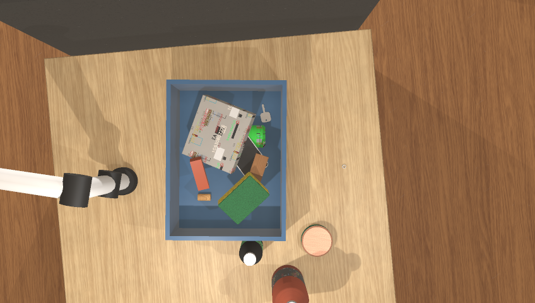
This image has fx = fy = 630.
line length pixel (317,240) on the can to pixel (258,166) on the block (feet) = 0.9
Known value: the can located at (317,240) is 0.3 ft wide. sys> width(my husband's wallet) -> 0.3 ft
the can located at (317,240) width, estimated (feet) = 0.3
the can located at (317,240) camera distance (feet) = 6.1
